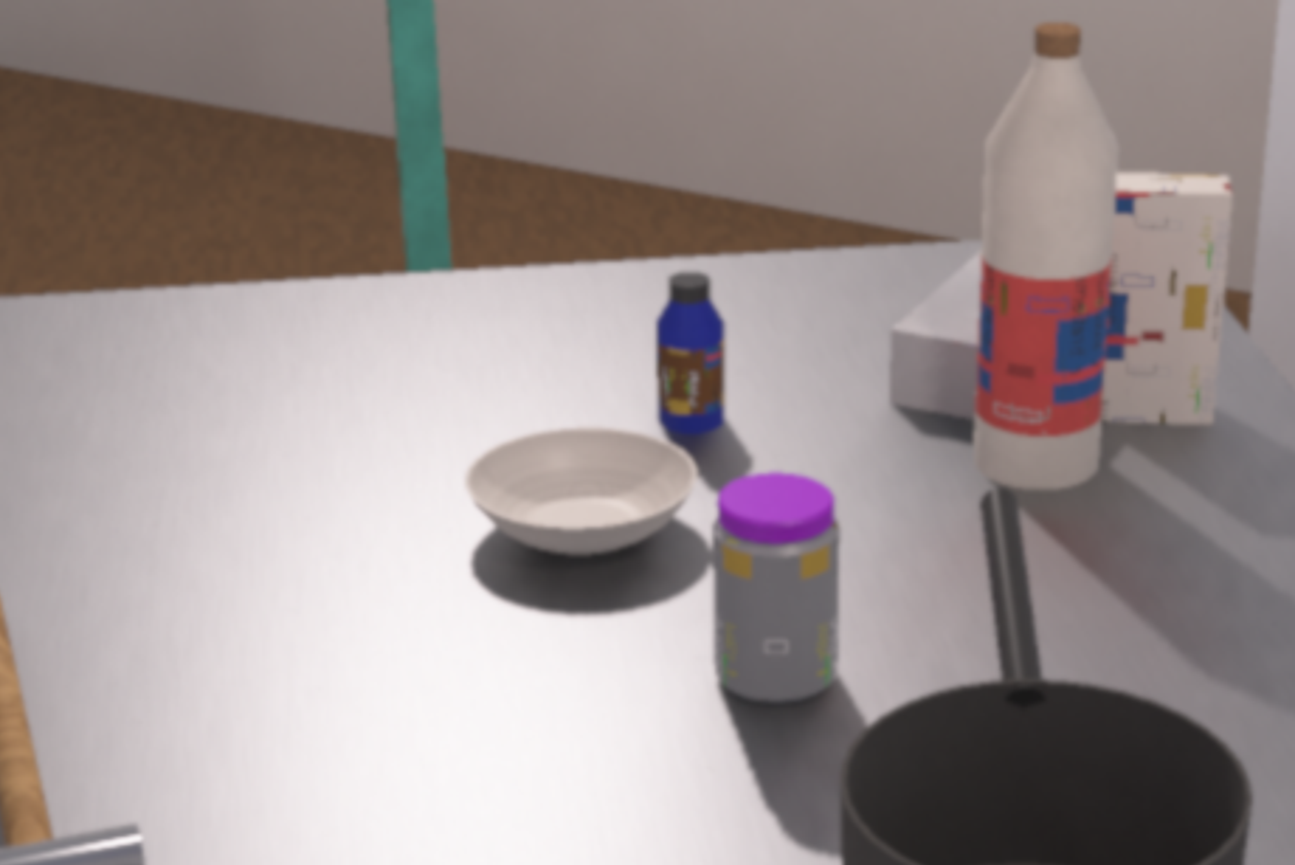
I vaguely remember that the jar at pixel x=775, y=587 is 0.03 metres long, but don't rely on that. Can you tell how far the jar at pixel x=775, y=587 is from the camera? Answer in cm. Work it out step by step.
Actual size ≈ 13.5 cm
Endpoints: (775, 474), (775, 702)
Size in the image = 702 - 474 = 228 px
Focal length ≈ 2640 px
Depth = focal length · actual size / size in the image = 2640 · 13.5 / 228 = 156.3 cm
